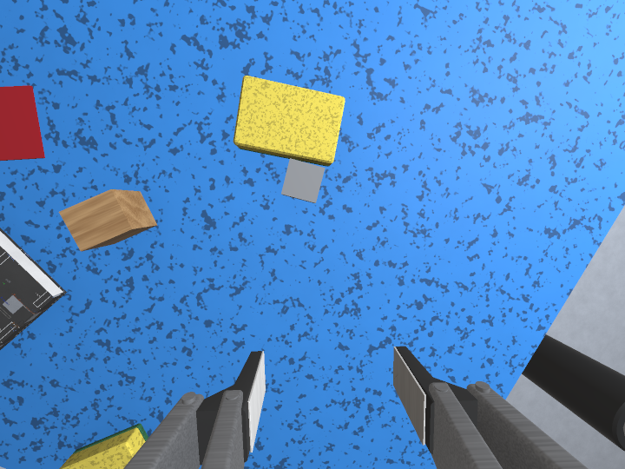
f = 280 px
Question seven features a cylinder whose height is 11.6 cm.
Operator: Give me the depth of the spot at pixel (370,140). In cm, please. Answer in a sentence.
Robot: I'd say 32.8 cm.
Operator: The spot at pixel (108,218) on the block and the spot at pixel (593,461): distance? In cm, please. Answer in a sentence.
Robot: They're about 246.1 cm apart.
